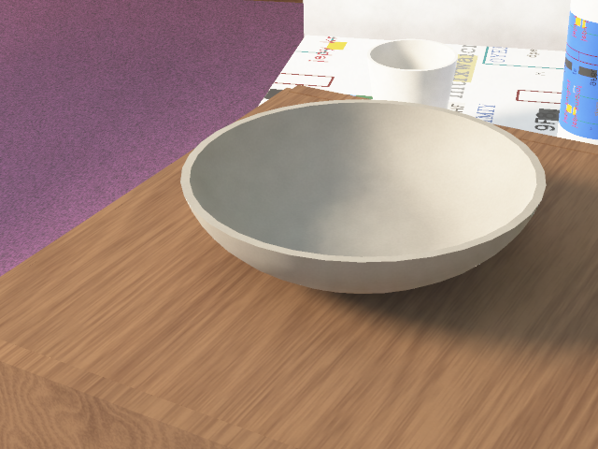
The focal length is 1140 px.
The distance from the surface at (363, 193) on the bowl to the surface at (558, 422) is 5.4 inches.
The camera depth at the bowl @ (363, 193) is 16.6 inches.
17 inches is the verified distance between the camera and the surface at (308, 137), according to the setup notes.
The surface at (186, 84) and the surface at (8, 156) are 25.6 inches apart.
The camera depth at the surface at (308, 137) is 17 inches.
